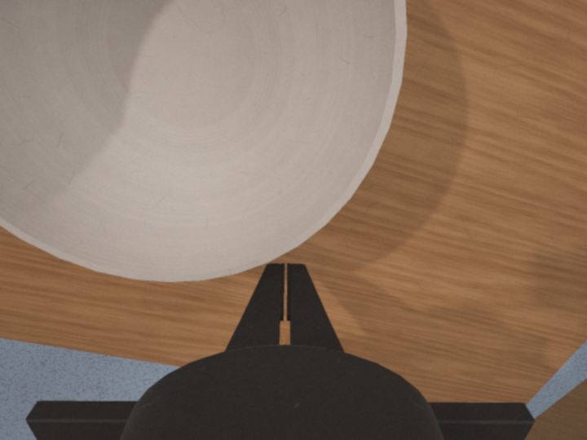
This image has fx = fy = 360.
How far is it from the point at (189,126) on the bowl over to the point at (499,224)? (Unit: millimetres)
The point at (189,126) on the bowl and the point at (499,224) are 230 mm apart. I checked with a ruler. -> 230 mm.
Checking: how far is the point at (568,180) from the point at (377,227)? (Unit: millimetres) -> 136 mm.
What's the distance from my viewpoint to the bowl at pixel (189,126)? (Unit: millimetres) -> 216 mm.
